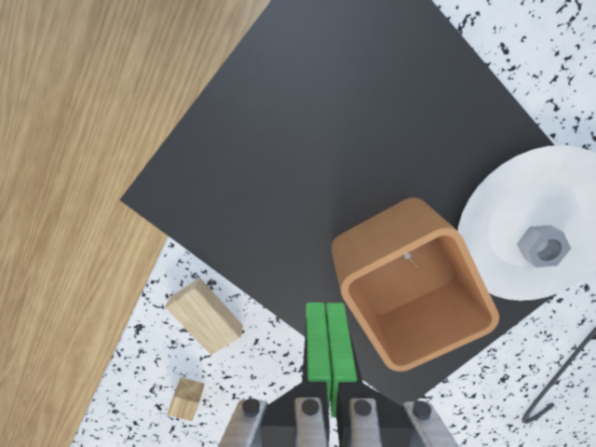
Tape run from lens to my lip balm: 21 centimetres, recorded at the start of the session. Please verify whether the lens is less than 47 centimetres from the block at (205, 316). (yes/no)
yes

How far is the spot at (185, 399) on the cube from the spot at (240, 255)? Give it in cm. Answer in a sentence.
I get 19 centimetres.

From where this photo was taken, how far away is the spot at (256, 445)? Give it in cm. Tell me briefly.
8.9 centimetres from the camera.

